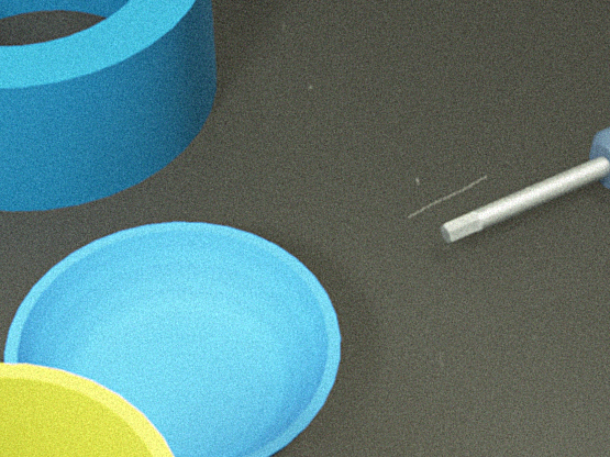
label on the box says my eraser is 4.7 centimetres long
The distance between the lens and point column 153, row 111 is 43.3 centimetres.
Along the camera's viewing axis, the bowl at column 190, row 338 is 40.1 centimetres out.
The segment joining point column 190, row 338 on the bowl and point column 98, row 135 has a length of 6.7 centimetres.
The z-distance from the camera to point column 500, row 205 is 42 centimetres.
